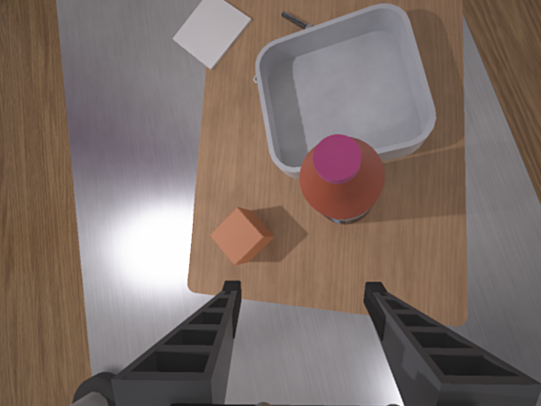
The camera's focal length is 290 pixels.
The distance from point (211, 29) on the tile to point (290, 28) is 12.9 centimetres.
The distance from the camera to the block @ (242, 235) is 35.4 centimetres.
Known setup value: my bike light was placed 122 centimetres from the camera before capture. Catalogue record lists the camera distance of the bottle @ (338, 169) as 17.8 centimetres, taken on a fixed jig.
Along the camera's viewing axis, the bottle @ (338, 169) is 17.8 centimetres out.
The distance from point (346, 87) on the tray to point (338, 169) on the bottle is 25.4 centimetres.
